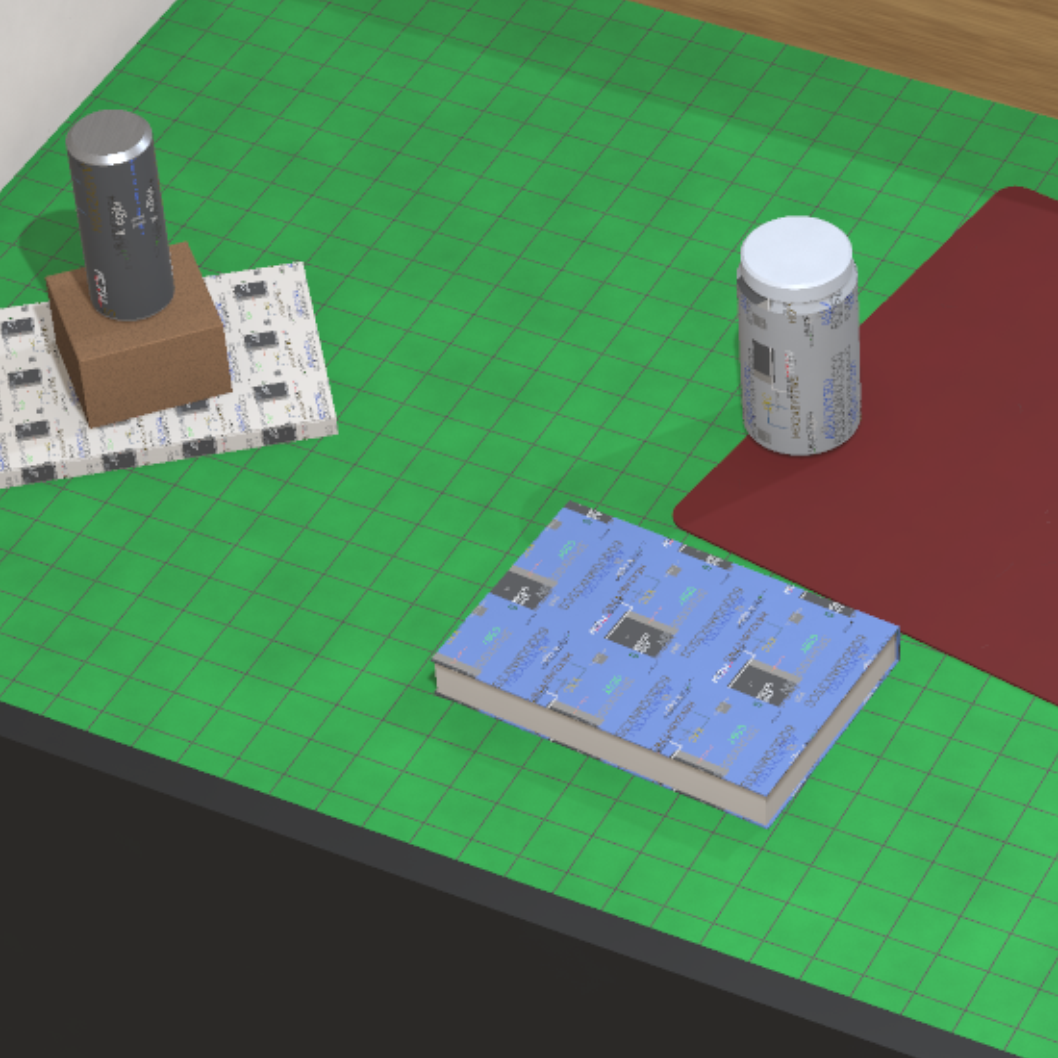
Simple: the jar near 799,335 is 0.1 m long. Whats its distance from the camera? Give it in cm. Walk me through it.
Real span ~ 10.0 cm, as given
Edge pixels: (794, 216), (803, 454)
Span in the image = sqrt((803 - 794)**2 + (454 - 216)**2) = 238 px
Focal length ~ 4980 px
Distance from the camera = focal length * real span / span in the image = 4980 * 10.0 / 238 = 209.2 cm
